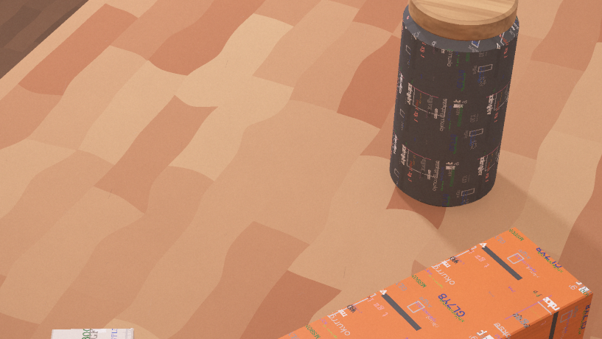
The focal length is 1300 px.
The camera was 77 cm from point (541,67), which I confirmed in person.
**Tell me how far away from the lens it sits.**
77 cm.

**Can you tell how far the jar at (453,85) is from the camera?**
61.6 cm.

